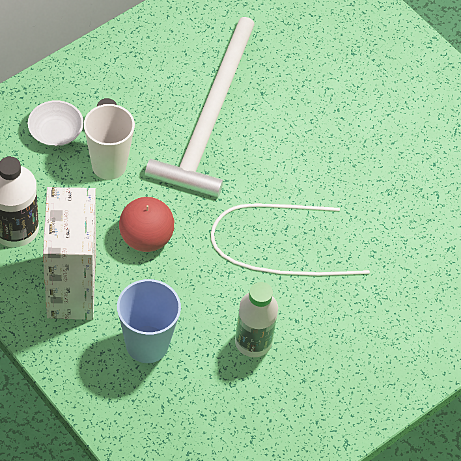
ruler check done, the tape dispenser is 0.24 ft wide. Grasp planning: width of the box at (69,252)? 0.2 ft
